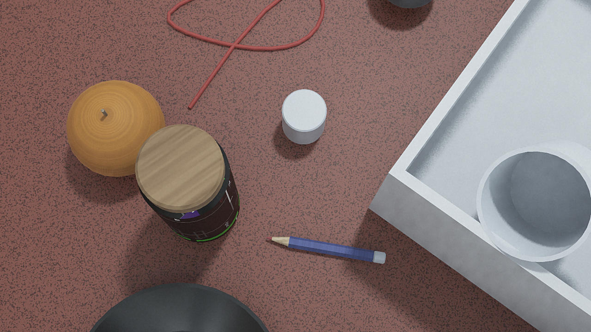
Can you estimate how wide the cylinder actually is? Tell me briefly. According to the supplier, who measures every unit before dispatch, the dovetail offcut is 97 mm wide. Maybe 34 mm.
